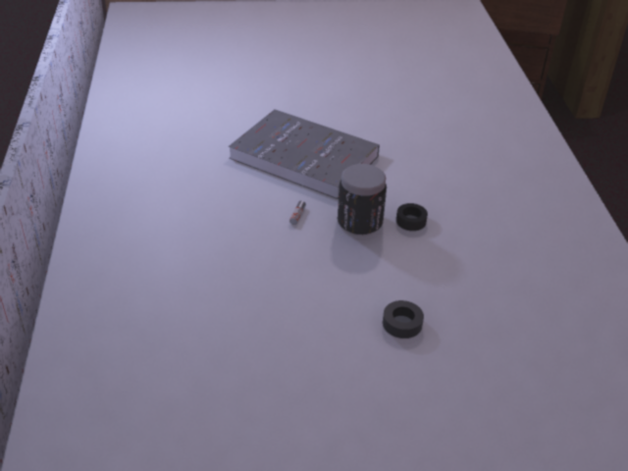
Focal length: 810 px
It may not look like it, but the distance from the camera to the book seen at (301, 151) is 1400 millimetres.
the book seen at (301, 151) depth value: 1400 millimetres
